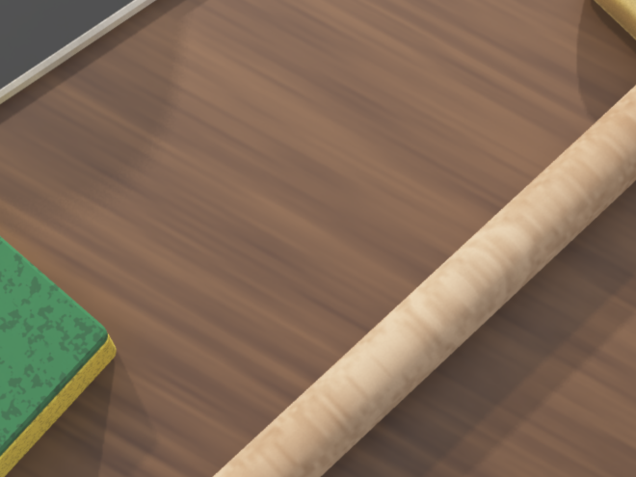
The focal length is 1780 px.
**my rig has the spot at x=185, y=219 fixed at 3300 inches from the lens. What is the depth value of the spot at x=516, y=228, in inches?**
24.1 inches

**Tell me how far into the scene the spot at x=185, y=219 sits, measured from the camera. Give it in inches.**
Roughly 25.2 inches. The 3300 inches figure must have the wrong number or unit.

